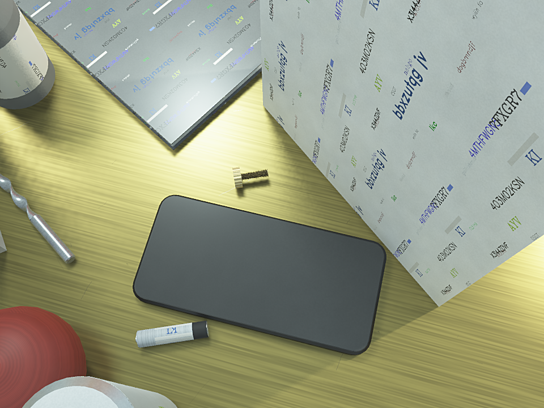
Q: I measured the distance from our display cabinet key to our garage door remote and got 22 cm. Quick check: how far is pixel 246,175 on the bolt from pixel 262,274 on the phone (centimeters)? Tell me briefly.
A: Close to 7 centimeters.
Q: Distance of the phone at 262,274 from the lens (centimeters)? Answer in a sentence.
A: The phone at 262,274 sits about 37.5 centimeters away.
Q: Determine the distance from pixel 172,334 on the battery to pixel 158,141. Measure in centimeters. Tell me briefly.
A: Approximately 14 centimeters.
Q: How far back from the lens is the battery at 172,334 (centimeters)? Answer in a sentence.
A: It's roughly 35.9 centimeters from the lens.
